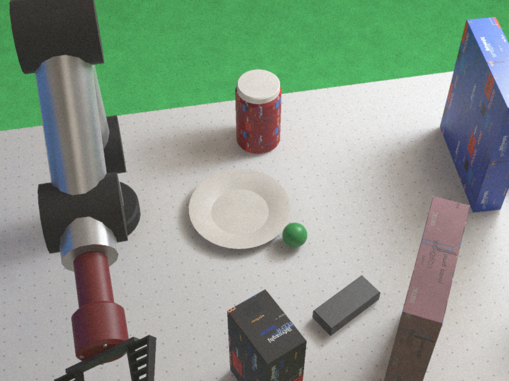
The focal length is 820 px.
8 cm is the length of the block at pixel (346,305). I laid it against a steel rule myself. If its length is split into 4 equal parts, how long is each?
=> 2 cm
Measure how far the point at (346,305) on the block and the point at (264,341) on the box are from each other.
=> 18.1 cm
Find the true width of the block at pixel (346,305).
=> 3.4 cm
